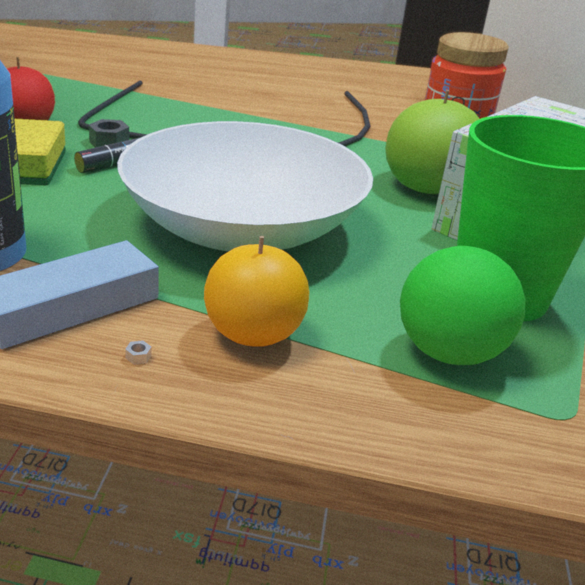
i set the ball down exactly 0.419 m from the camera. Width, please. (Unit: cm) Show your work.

Distance = 41.9 cm, as given
Edges: (400, 305), (524, 305)
Size in pixels = 524 - 400 = 124 px
Focal length ~ 770 px
Real size = distance * size in pixels / focal length = 41.9 * 124 / 770 = 6.7 cm
